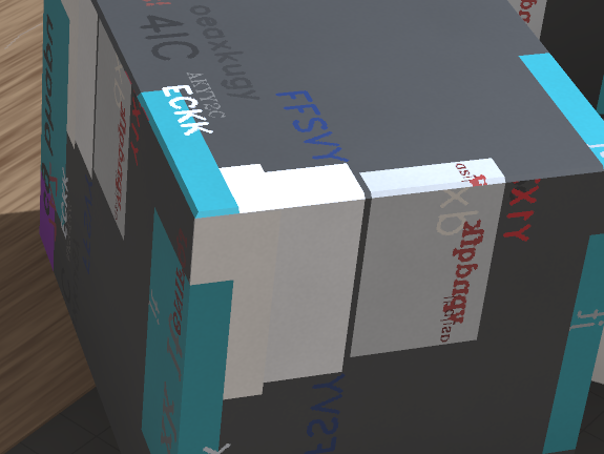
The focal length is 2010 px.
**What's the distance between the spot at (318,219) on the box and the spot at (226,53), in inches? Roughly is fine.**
Taking depth into account, the spot at (318,219) on the box and the spot at (226,53) are 2 inches apart.

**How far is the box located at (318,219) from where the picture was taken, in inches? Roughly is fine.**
The depth of the box located at (318,219) is 14 inches.

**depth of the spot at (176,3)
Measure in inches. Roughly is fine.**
The depth of the spot at (176,3) is 16 inches.

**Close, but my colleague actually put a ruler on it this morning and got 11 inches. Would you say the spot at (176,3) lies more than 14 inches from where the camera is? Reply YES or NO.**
NO.

